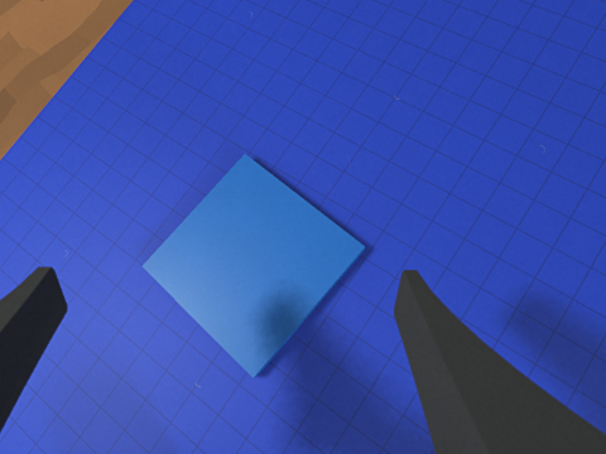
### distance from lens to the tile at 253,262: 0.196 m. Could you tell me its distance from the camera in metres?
0.196

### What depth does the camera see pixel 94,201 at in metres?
0.222

